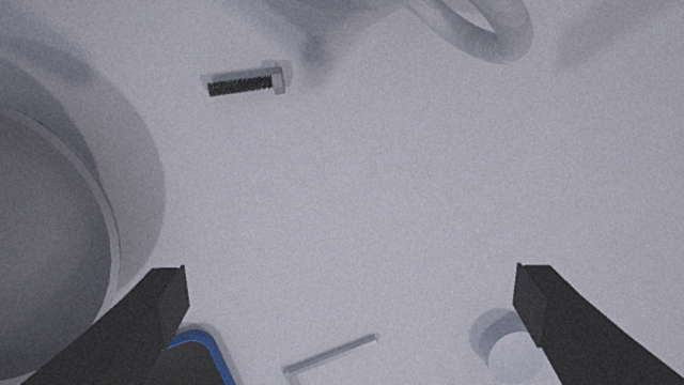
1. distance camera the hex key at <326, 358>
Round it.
0.23 m.
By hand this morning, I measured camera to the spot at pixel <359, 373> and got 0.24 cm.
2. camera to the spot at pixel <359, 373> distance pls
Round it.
It looks closer to 0.24 m, so I'd double-check that 0.24 cm.
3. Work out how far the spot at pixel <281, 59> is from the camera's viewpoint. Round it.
0.2 m.
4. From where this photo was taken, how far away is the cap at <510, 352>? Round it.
0.23 m.
